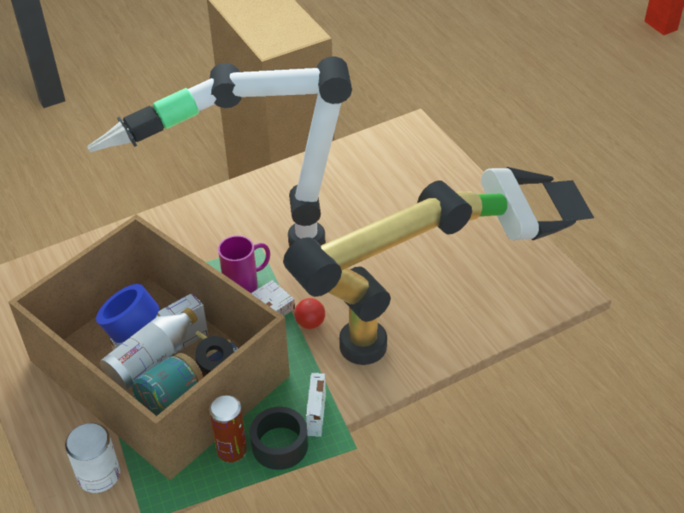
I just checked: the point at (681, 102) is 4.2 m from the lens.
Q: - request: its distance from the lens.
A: 4.2 m
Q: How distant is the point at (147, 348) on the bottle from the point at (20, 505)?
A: 1.35 m
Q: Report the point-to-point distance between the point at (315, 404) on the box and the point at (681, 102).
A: 2.84 m
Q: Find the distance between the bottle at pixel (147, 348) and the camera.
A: 1.87 m
